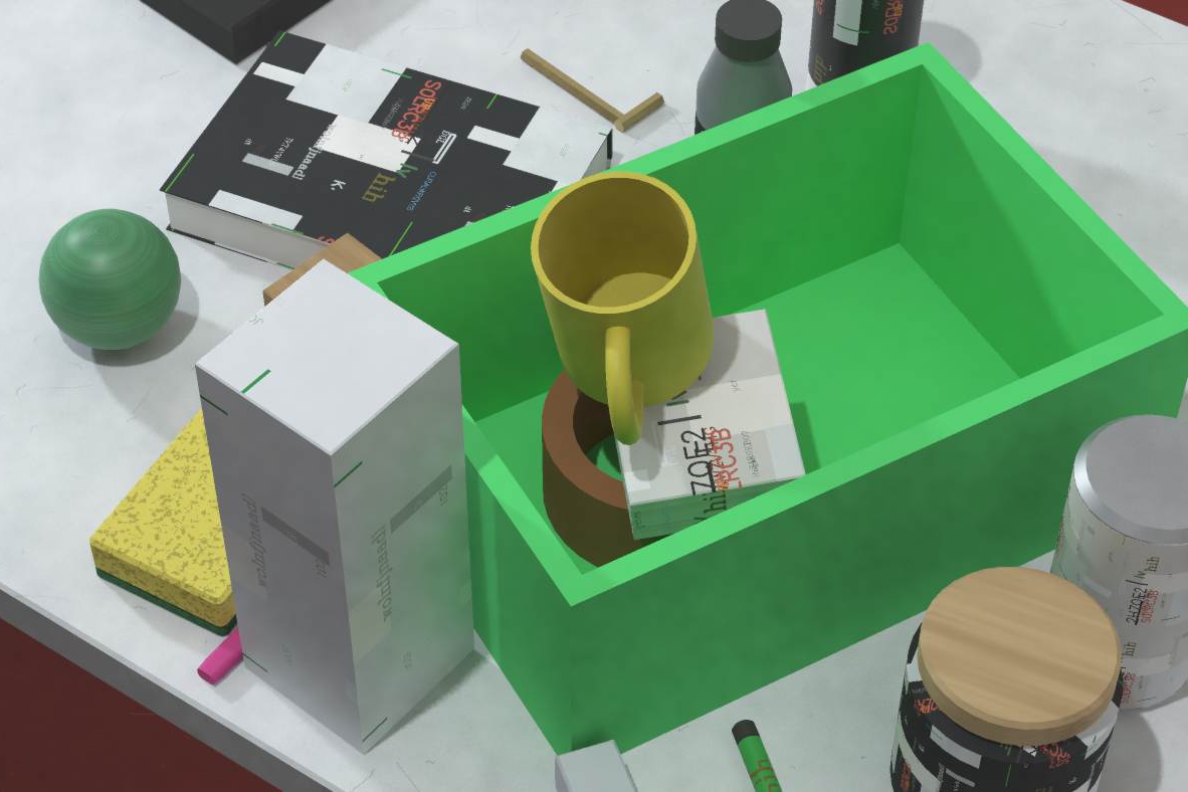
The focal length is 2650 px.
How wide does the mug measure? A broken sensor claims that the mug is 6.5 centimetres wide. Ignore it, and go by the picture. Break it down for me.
Depth ≈ 108.1 cm
Edges: (552, 327), (705, 283)
Size in the image = √((705 − 552)² + (327 − 283)²) = 159 px
Physical size = depth × size in the image ÷ focal length = 108.1 × 159 ÷ 2650 = 6.5 cm
